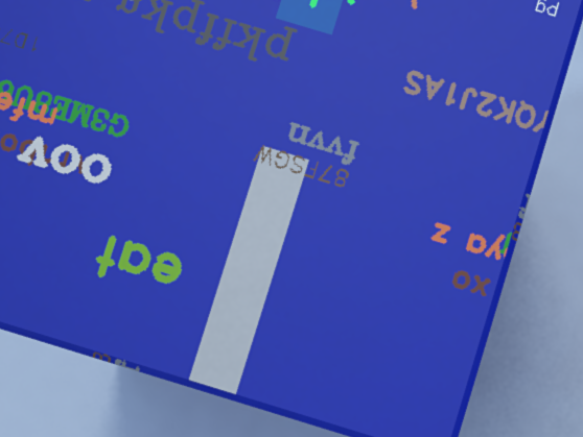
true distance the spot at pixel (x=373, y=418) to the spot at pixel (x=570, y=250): 20.5 cm
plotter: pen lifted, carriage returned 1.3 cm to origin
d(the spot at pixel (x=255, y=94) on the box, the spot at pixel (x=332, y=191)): 1.4 cm
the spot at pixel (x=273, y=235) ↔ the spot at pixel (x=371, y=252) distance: 1.1 cm
